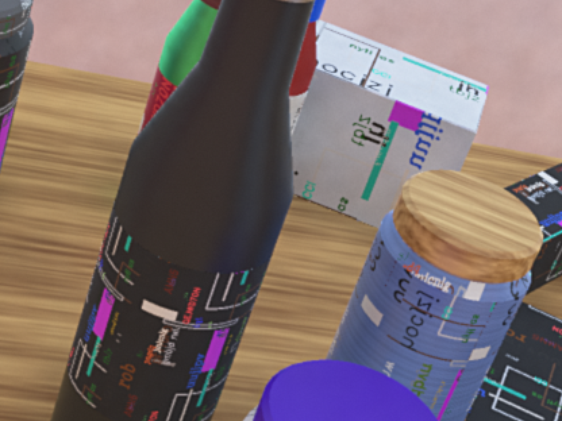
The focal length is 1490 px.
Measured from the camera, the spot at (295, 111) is 74.3 cm away.
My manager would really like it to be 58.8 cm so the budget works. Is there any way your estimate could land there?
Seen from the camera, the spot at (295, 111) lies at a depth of 74.3 cm.
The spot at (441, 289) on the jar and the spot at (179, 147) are 11.4 cm apart.
